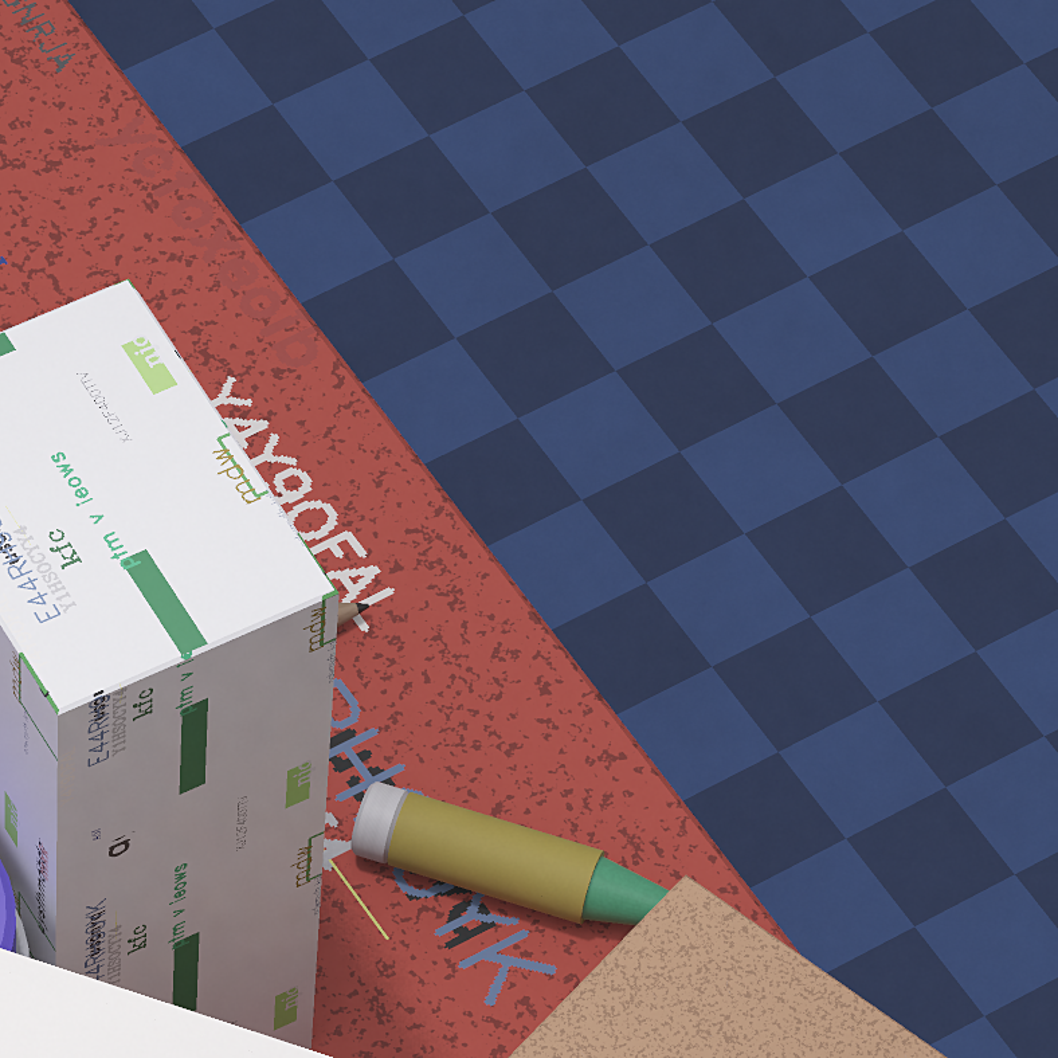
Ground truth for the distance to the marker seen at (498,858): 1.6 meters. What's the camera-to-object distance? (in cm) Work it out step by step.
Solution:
Distance = 160.0 cm, as given
No estimate is needed, so the answer is 160.0 cm.
